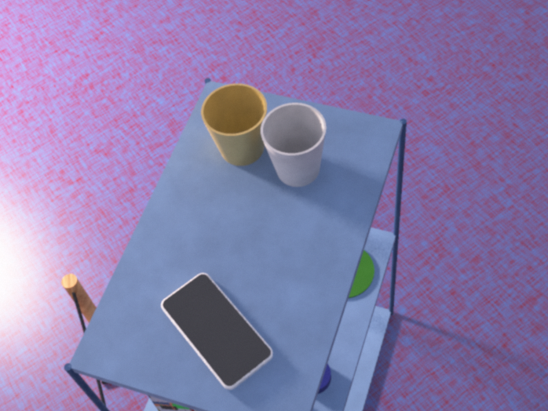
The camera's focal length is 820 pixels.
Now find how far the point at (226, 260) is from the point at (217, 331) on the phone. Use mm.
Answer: 102
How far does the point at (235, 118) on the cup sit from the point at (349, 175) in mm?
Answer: 177
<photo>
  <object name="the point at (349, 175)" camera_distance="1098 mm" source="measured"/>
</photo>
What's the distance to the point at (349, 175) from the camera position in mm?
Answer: 1098
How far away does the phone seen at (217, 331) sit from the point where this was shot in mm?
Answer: 988
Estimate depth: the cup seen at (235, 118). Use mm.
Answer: 1130
